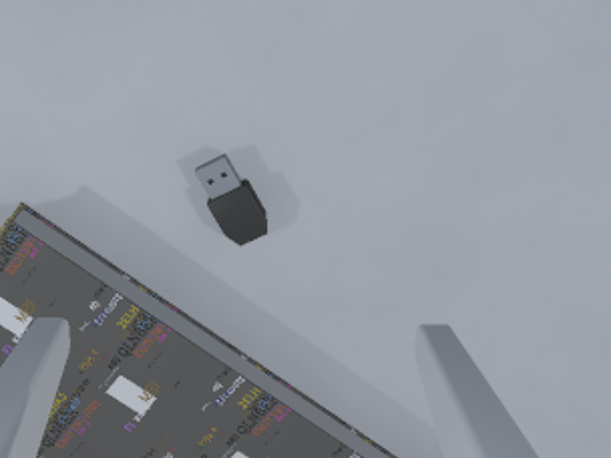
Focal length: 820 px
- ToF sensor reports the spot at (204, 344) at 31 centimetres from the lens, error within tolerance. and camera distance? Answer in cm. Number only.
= 31
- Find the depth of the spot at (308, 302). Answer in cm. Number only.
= 31
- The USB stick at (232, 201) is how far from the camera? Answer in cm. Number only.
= 29
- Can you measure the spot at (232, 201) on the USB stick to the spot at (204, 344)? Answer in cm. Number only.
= 6
